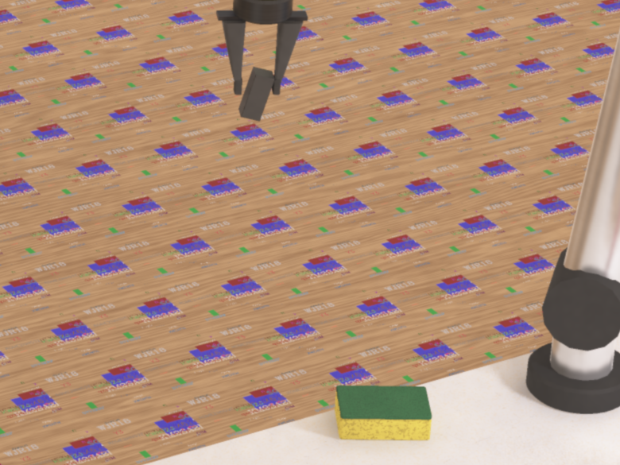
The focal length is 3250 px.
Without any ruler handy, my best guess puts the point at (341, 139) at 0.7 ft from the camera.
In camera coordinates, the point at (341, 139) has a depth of 22 ft.
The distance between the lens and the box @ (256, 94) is 13.2 ft.
